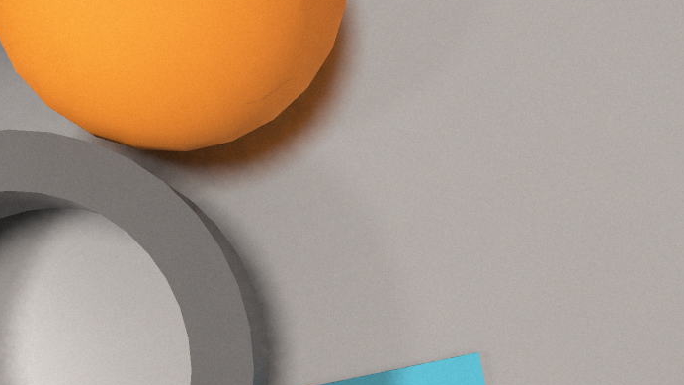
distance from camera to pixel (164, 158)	38.1 centimetres
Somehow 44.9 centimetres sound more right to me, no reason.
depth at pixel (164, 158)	38.1 centimetres
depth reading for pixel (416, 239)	37.8 centimetres
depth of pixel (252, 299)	35.9 centimetres
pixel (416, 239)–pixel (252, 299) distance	4.4 centimetres
